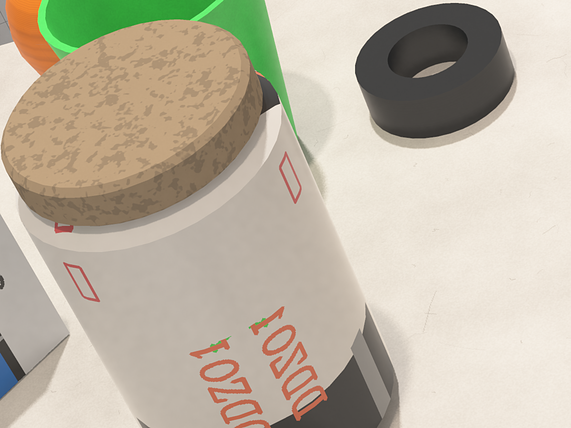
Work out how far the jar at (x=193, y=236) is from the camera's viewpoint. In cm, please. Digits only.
52.8
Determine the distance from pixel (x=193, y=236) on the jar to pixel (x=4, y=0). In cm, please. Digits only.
62.8
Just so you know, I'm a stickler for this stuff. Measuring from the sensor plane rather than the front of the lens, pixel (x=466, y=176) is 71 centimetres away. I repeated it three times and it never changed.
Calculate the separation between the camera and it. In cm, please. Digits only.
71
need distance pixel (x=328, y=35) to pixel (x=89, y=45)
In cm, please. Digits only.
23.3
